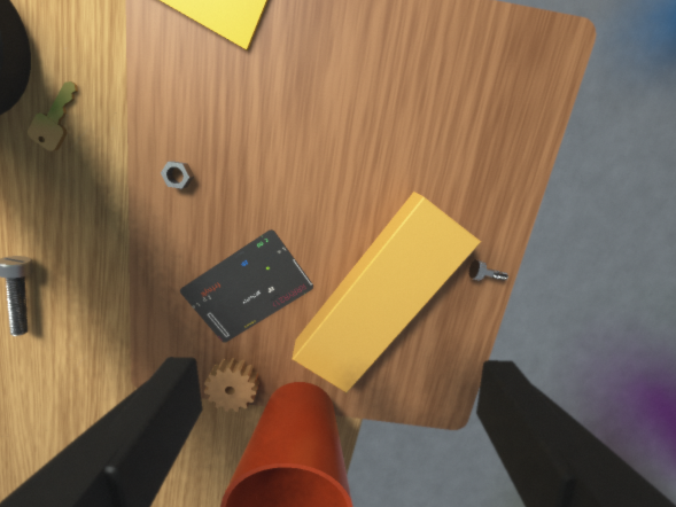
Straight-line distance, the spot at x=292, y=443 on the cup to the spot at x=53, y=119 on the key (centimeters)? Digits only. 25.2
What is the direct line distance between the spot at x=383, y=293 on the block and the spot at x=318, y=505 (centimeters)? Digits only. 15.5
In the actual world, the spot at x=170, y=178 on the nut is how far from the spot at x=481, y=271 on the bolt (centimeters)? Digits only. 21.8
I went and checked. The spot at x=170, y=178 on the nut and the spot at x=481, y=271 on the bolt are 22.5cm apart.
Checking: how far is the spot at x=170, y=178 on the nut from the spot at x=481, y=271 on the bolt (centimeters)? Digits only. 22.5
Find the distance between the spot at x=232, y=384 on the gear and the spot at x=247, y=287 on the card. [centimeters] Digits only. 8
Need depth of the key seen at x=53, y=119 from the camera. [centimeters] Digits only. 21.5
